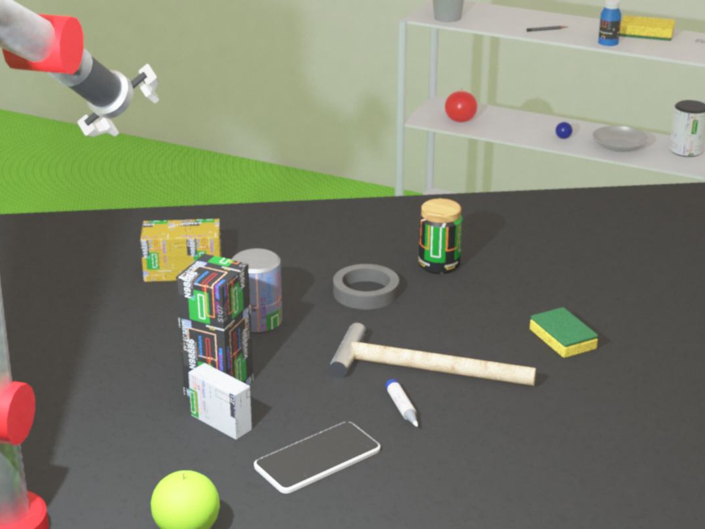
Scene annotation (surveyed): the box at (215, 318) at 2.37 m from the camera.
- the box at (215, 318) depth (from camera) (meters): 2.37
